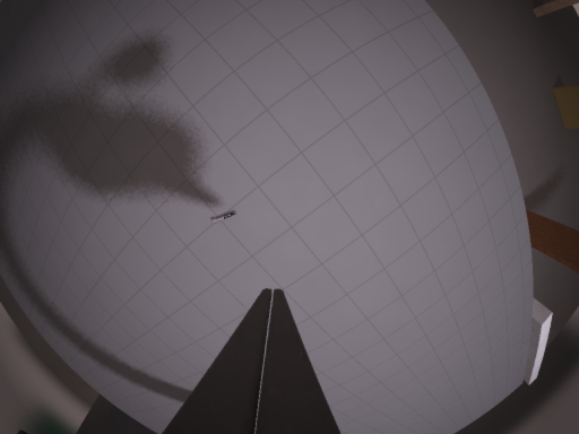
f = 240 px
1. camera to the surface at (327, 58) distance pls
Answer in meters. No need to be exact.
0.17 meters.
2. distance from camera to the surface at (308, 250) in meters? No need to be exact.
0.21 meters.
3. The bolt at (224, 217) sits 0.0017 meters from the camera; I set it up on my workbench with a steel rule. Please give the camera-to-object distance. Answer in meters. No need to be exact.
It looks closer to 0.2 meters, so I'd double-check that 0.0017 meters.
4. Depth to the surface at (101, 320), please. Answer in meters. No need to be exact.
0.24 meters.
